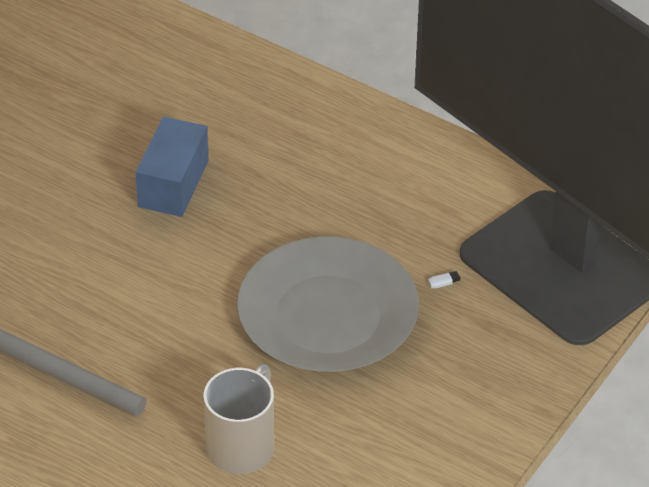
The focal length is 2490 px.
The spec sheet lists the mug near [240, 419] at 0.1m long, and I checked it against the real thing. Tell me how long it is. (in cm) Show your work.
Physical size: about 10.0 cm, as given
There's nothing to calculate: the length is 10.0 cm.
